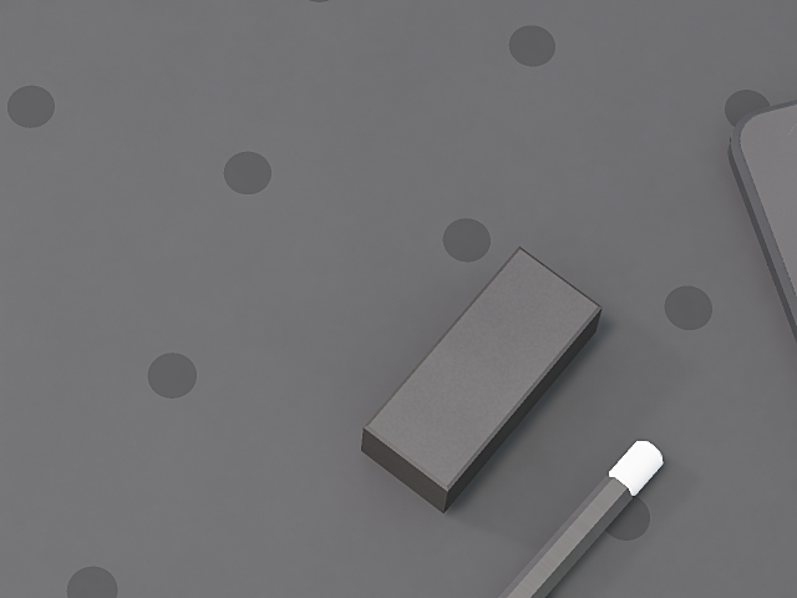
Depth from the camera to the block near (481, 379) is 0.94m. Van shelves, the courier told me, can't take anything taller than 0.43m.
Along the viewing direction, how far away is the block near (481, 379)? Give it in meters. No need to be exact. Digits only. 0.94
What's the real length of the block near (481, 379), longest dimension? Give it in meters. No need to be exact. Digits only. 0.08
